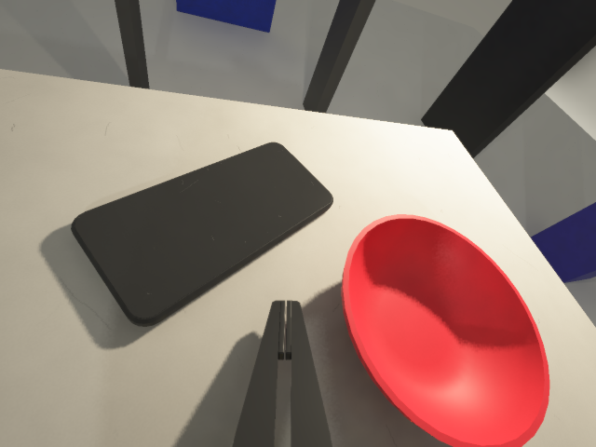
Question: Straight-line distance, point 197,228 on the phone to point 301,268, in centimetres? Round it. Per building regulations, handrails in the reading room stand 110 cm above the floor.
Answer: I'd say 6 cm.

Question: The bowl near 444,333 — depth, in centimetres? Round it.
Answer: Around 17 cm.

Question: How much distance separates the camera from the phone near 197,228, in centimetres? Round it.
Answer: Depth: 15 cm.

